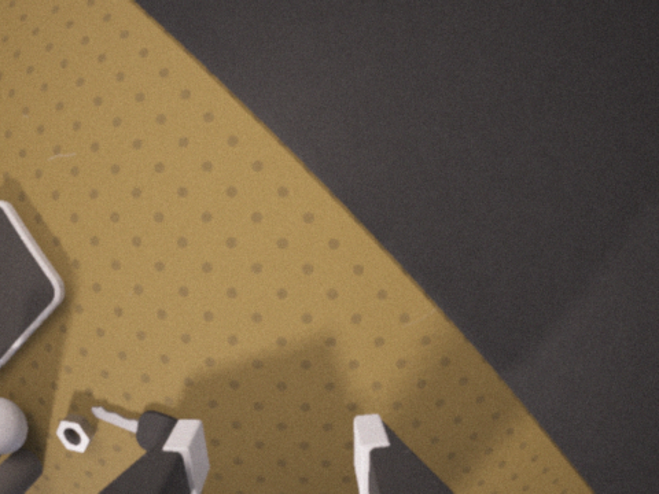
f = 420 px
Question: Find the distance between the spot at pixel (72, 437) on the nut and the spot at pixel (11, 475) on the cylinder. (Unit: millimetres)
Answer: ~50 millimeters.

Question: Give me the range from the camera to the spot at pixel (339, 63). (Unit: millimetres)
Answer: ~1007 millimeters.

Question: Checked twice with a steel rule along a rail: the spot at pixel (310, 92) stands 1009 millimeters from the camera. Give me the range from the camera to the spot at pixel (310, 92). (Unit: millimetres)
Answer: 1009 millimeters.

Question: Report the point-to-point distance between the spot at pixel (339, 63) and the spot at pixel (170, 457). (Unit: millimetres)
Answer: ~1061 millimeters.

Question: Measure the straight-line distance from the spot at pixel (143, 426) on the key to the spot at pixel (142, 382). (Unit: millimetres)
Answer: ~26 millimeters.

